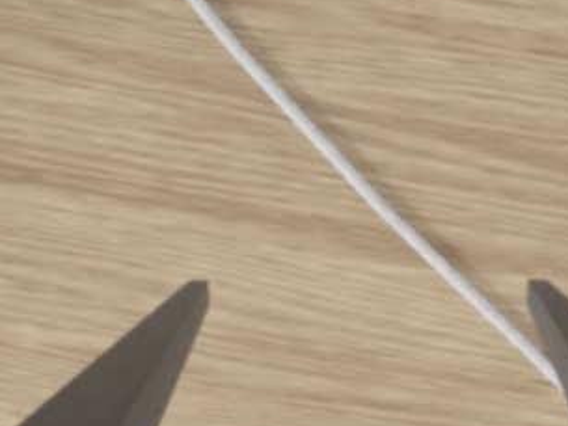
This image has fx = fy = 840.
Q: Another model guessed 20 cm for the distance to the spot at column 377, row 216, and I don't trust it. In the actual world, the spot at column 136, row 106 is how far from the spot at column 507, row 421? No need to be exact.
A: Close to 23 cm.
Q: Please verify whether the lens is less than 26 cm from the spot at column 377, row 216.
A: nope
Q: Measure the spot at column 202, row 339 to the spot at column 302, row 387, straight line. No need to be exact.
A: About 5 cm apart.
